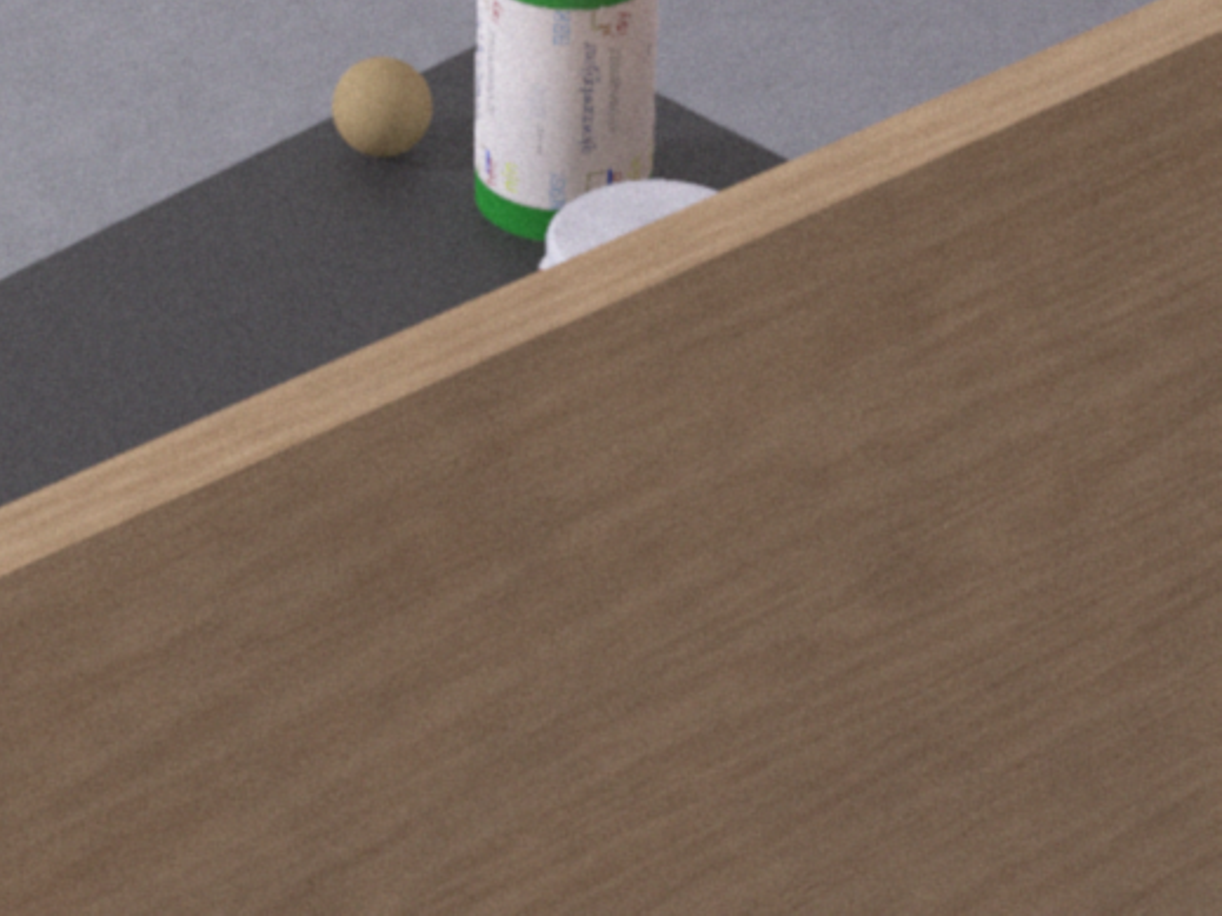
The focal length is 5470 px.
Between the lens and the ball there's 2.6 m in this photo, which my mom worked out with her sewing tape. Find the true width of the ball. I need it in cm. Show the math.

Depth ≈ 260.0 cm, as given
Edge pixels: (333, 107), (429, 107)
Apparent size = 429 - 333 = 96 px
Physical size = depth × apparent size / focal length = 260.0 × 96 / 5470 = 4.6 cm
